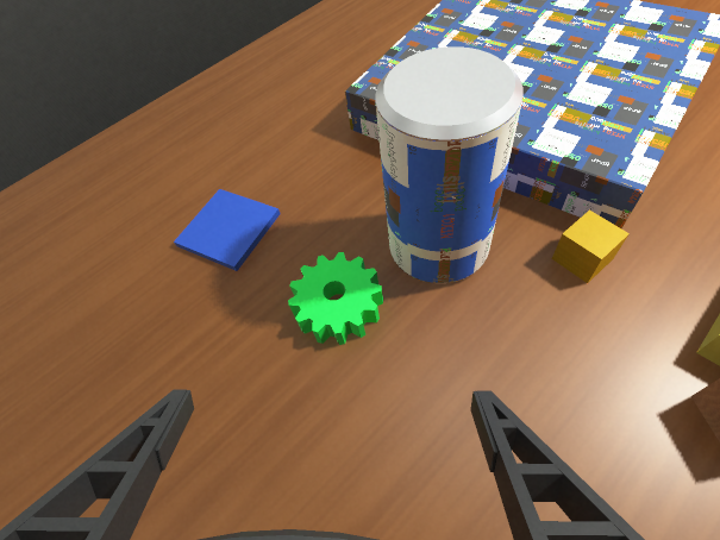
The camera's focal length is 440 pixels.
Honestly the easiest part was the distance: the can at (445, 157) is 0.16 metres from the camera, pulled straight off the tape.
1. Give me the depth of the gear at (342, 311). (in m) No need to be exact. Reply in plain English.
It's 0.22 metres away.
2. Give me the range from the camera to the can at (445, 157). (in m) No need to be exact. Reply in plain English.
0.16 metres from the camera.
